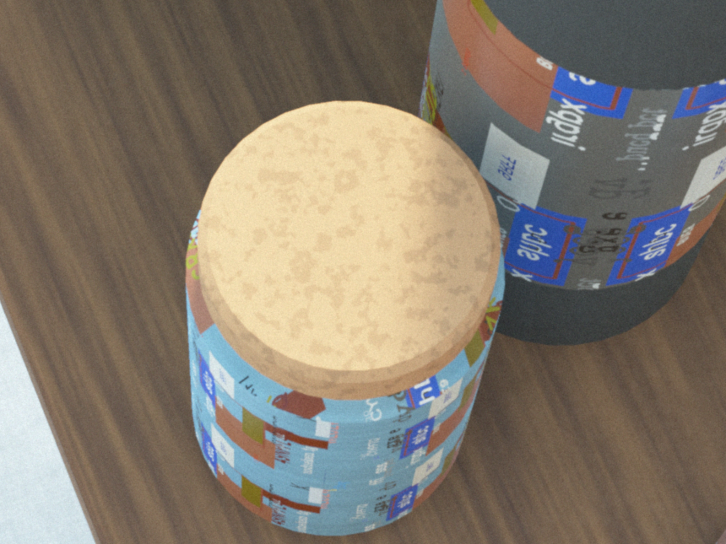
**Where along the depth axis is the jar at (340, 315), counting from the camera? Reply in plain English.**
50.1 cm.

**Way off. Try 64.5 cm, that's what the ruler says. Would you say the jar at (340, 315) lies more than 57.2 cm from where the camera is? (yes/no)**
yes

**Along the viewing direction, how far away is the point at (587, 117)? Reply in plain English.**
That's 64.3 cm.

